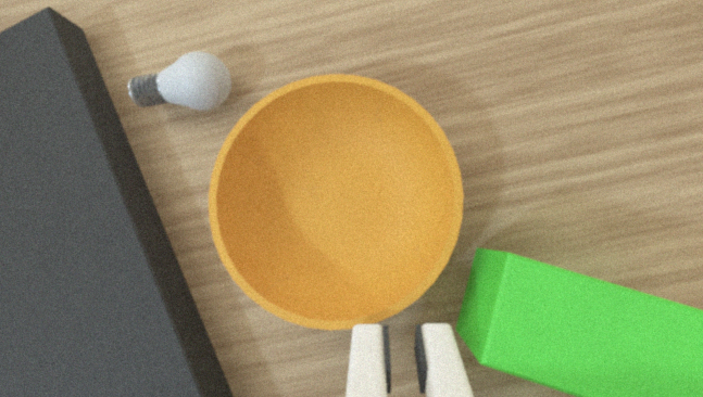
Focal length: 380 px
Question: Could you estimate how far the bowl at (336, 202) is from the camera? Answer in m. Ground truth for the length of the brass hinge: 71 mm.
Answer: Approximately 0.161 metres

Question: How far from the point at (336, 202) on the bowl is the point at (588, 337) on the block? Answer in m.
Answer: Approximately 0.098 metres

